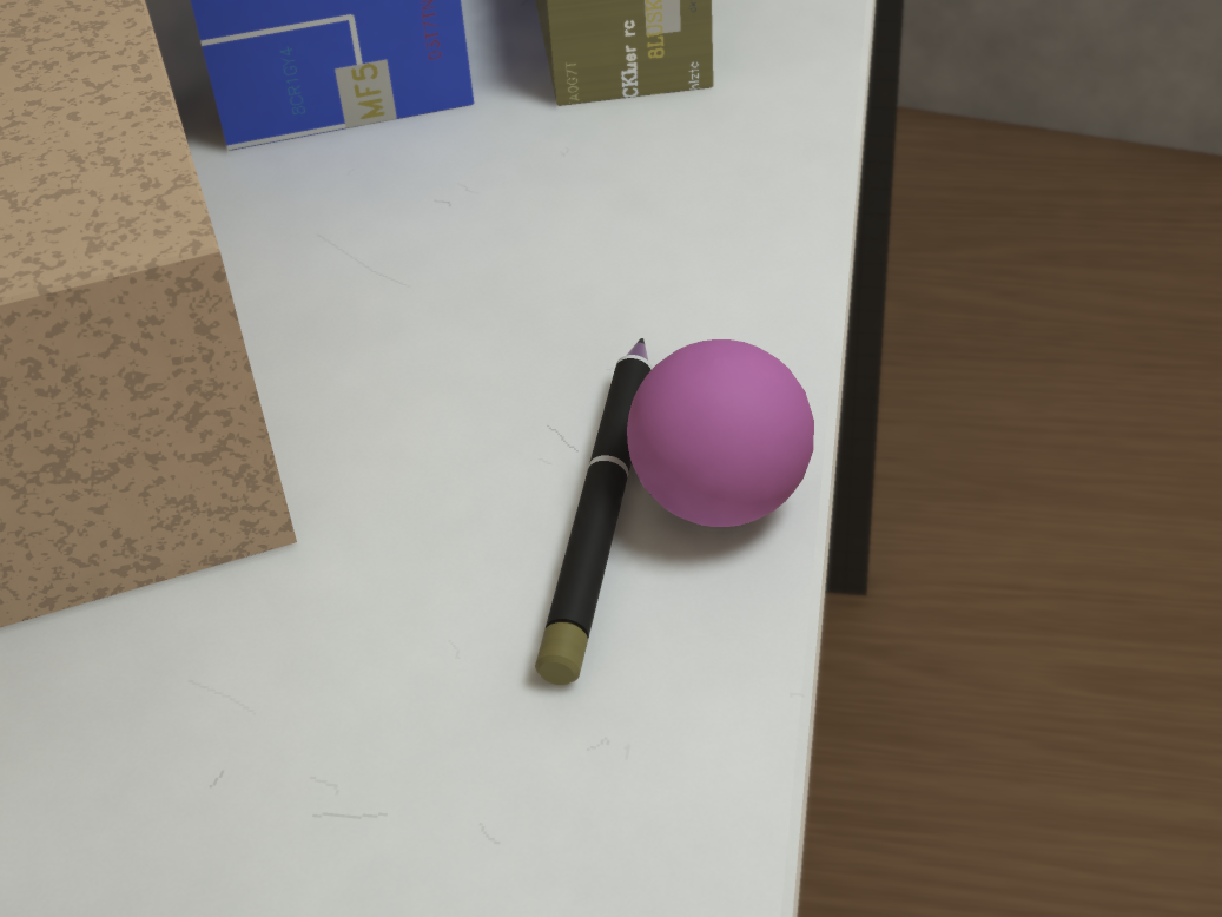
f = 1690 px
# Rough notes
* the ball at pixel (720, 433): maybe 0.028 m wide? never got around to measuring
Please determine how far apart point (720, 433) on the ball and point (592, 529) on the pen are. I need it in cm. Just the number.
3.7
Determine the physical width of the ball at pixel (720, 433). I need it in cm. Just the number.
3.9
